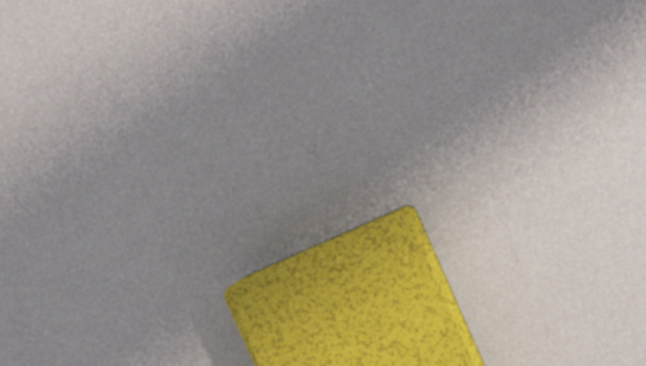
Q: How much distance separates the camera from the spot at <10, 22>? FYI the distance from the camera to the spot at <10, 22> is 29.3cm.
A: 29.3cm from the camera.
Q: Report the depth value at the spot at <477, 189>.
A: 27.4cm from the camera.
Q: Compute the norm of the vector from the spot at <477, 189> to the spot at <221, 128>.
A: It comes to 9.1cm.
